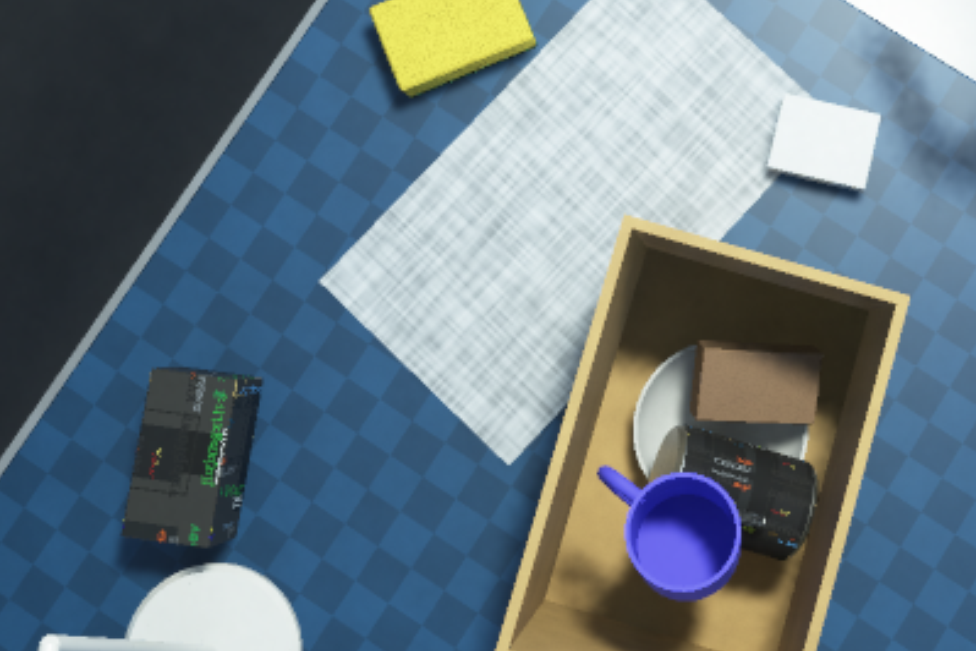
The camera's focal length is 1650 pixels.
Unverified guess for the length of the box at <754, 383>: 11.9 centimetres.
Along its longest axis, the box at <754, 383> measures 9.6 centimetres.
